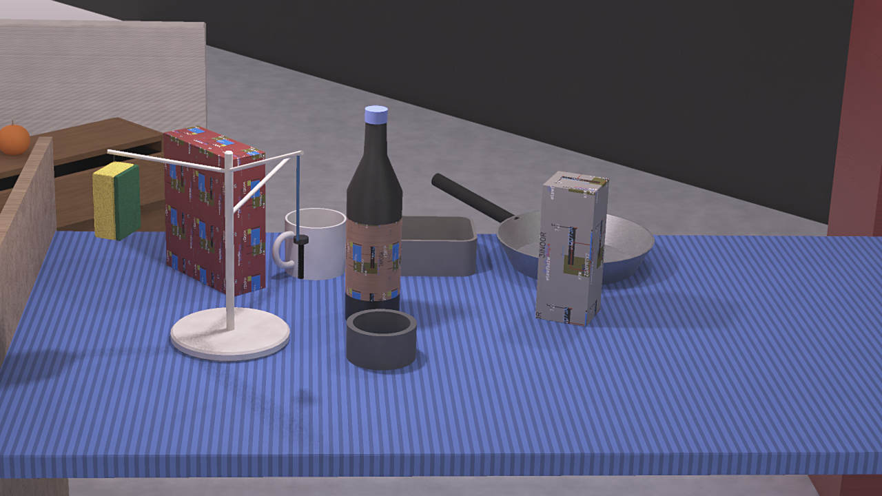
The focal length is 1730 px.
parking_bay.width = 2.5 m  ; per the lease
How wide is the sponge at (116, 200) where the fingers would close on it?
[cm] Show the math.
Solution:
Distance from the camera ≈ 218.9 cm
Endpoints: (94, 202), (139, 200)
Apparent size = √((139 − 94)² + (202 − 200)²) = 45 px
Real size = distance from the camera × apparent size ÷ focal length = 218.9 × 45 ÷ 1730 = 5.7 cm
